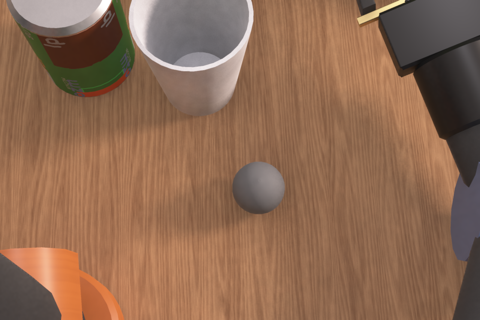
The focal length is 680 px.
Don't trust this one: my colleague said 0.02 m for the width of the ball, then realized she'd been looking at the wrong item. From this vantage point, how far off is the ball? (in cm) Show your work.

Actual span ≈ 3.8 cm
Edges: (232, 189), (284, 186)
Span in the image = √((284 - 232)² + (189 - 186)²) = 52 px
Distance from the camera = focal length × actual span / span in the image = 680 × 3.8 / 52 = 49.7 cm
